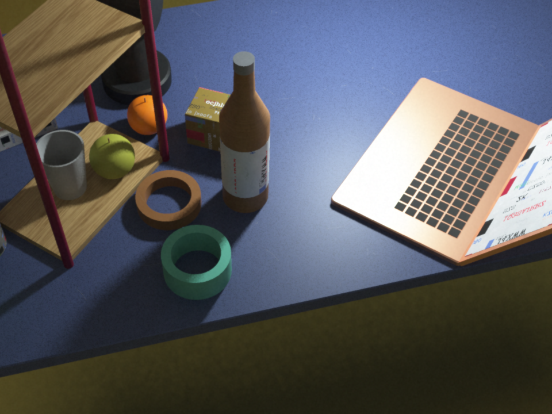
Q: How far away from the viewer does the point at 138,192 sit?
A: It's roughly 132.6 cm from the lens.
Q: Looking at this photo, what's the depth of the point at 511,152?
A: The camera is 141.3 cm from the point at 511,152.
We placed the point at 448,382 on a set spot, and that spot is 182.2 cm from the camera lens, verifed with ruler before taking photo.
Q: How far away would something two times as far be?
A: That would be 364.4 cm.
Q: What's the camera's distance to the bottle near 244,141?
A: Depth: 119.7 cm.
